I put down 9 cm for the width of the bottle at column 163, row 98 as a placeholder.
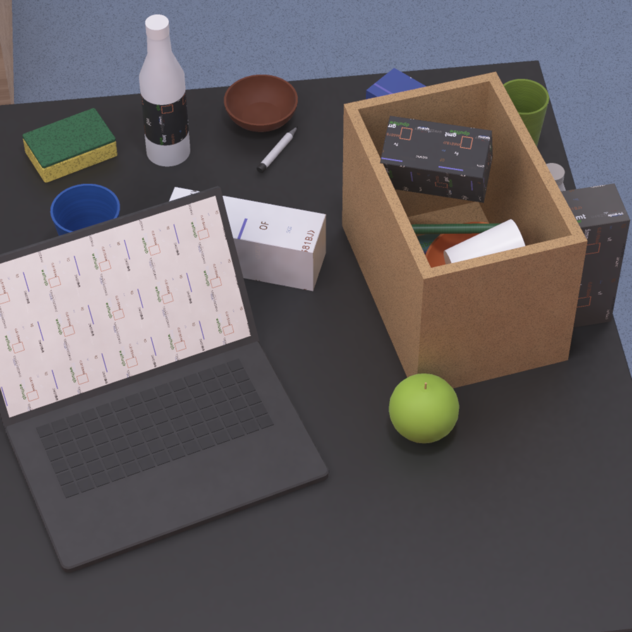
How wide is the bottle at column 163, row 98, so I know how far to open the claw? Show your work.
Depth ≈ 242.0 cm
Opposite edges: (140, 92), (185, 88)
Size in pixels = √((185 - 140)² + (92 - 88)²) = 45 px
Focal length ≈ 1840 px
Actual size = depth × size in pixels / focal length = 242.0 × 45 / 1840 = 5.9 cm
